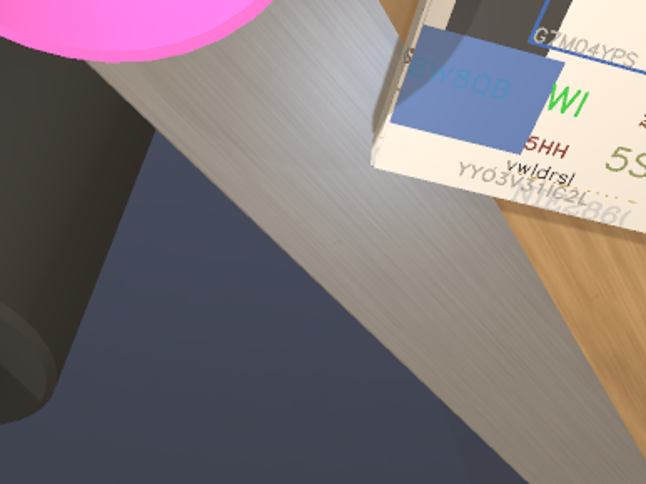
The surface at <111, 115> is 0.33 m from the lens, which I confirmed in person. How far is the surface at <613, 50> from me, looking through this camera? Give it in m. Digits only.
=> 0.184
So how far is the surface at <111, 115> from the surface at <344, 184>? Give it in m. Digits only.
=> 0.135
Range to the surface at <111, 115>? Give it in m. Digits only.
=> 0.33
